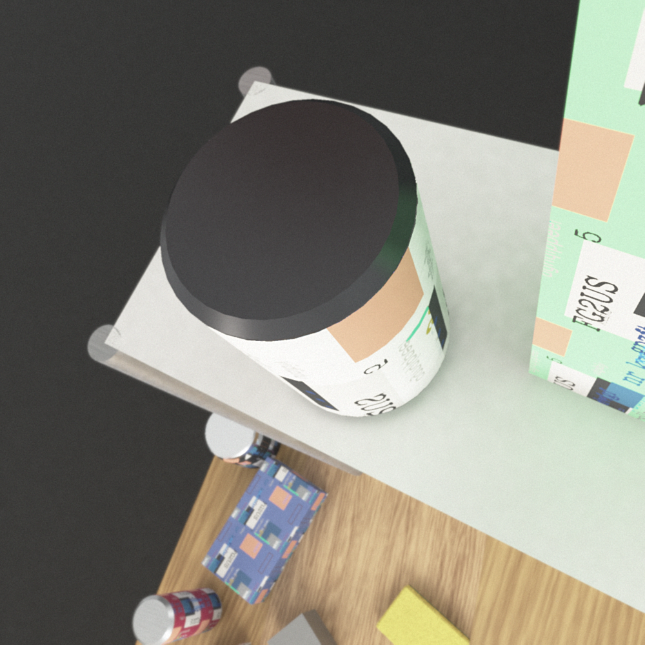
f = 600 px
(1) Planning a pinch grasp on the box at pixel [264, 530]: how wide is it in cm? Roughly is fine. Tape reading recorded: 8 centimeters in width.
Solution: 8 centimeters
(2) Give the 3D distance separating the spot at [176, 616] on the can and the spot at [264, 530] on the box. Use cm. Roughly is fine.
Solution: 12 centimeters
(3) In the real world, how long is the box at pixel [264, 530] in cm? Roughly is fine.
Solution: 14 centimeters
